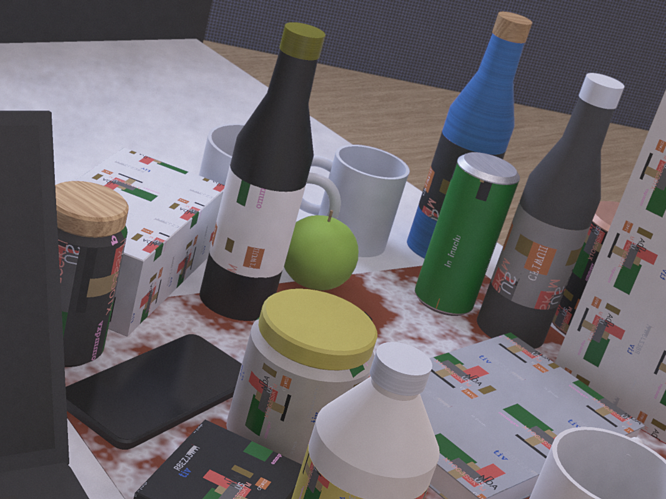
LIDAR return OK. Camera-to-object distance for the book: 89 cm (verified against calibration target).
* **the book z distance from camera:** 89 cm
